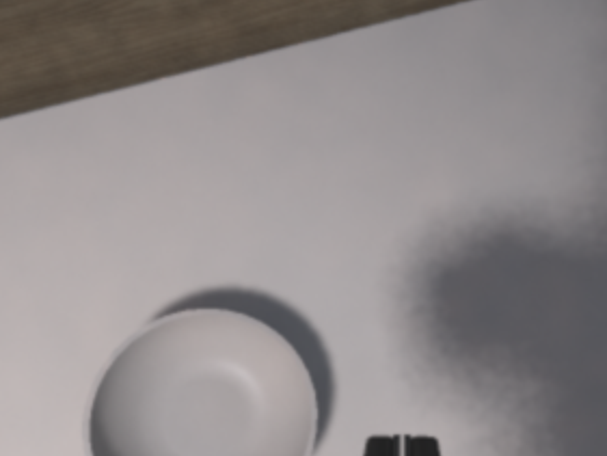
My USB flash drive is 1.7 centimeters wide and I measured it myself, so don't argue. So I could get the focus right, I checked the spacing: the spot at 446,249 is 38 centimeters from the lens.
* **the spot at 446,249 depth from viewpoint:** 38 centimeters
